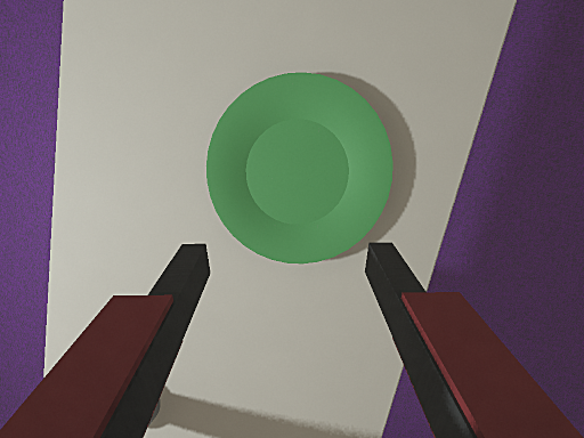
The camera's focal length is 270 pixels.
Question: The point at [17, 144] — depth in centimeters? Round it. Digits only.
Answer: 150

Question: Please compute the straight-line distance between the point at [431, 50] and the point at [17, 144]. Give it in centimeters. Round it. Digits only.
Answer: 207

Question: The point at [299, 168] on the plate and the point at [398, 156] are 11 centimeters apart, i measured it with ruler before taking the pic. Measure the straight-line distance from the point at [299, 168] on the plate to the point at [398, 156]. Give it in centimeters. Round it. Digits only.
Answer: 11

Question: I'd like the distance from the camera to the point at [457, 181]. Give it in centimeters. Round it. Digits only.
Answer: 29

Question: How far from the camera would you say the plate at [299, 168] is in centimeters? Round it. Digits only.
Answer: 31

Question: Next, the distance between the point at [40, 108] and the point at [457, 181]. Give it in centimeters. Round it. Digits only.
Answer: 191

